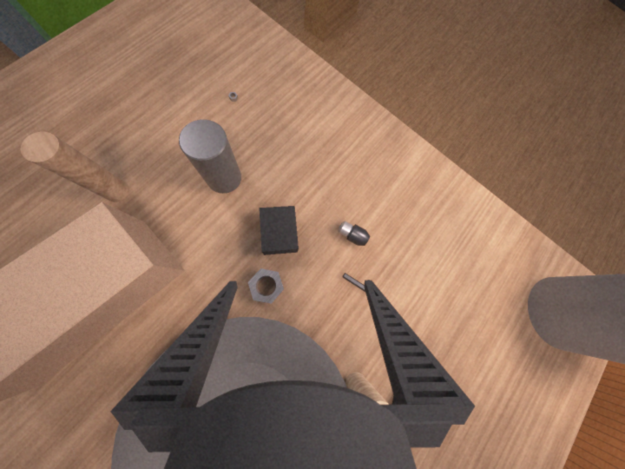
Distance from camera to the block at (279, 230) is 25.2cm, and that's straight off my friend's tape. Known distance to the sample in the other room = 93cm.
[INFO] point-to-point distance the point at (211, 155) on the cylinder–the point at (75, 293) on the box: 14.8cm
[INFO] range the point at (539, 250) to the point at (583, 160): 182.3cm
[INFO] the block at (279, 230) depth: 25.2cm
